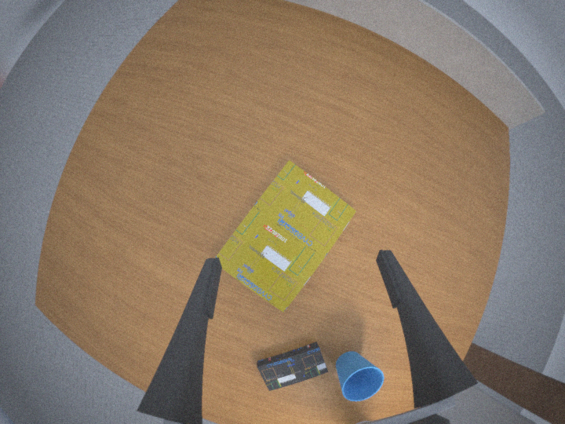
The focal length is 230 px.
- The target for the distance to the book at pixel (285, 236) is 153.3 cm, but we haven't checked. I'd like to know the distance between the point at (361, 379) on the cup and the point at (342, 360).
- 6.7 cm
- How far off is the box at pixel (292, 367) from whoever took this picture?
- 39.3 cm
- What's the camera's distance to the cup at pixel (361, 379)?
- 38.5 cm
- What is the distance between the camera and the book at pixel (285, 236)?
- 43 cm
